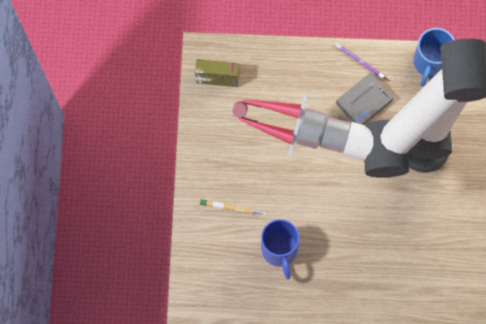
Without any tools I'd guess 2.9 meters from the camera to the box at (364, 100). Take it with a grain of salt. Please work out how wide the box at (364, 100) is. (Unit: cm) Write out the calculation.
Distance from the camera: about 285.2 cm
Endpoints: (346, 115), (382, 86)
Apparent size = sqrt((382 - 346)^2 + (115 - 86)^2) = 46 px
Focal length: about 1450 px
Real size = distance from the camera * apparent size / focal length = 285.2 * 46 / 1450 = 9.0 cm
